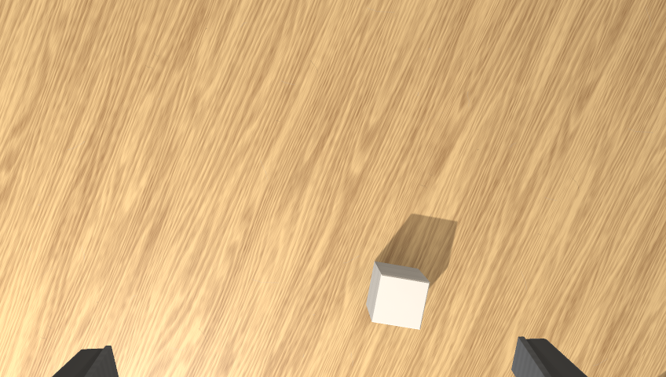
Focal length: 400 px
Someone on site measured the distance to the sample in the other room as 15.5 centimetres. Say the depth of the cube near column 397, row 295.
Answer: 34.3 centimetres.
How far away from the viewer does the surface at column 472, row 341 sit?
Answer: 39.4 centimetres.
